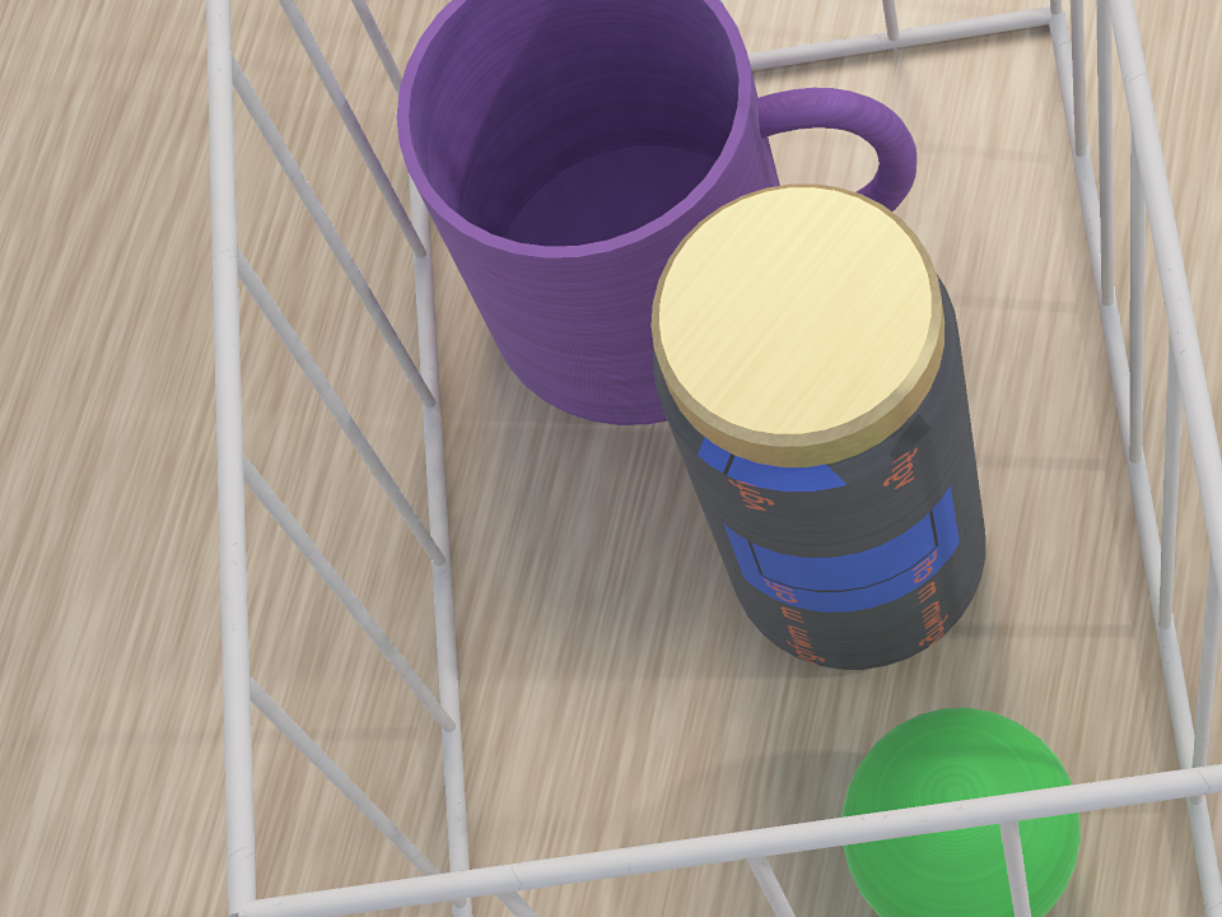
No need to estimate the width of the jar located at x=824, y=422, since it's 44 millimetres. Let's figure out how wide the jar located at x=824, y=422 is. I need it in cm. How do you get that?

True size ≈ 4.4 cm (from the question)
So the width is 4.4 cm.
